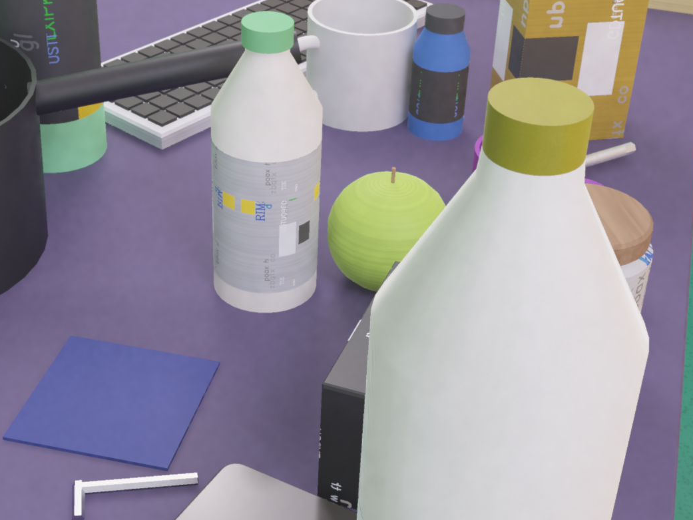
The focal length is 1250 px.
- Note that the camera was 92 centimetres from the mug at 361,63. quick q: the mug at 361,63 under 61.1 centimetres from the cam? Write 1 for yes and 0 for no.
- 0
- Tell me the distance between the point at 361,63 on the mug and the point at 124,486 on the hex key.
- 41.2 centimetres.
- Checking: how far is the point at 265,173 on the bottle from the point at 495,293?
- 37.1 centimetres.
